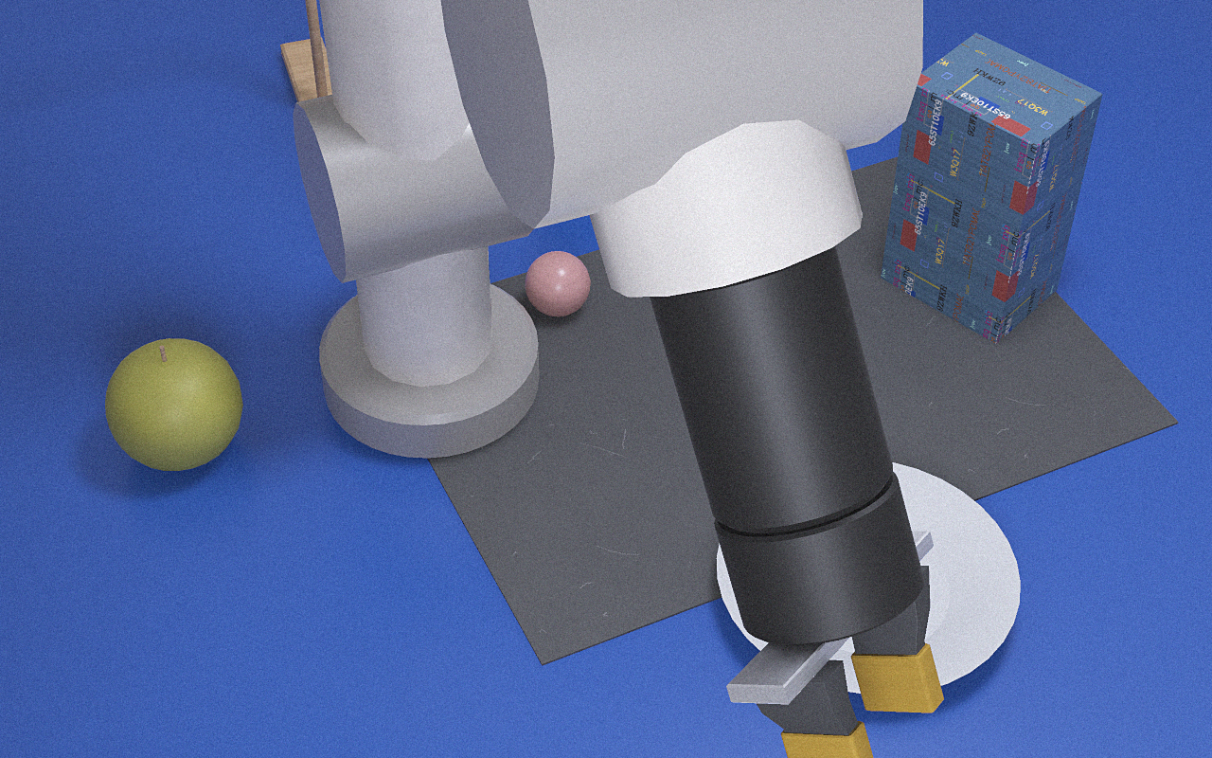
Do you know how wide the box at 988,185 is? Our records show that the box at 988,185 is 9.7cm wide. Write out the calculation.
Physical span = 9.7 cm (given)
So the width is 9.7 cm.
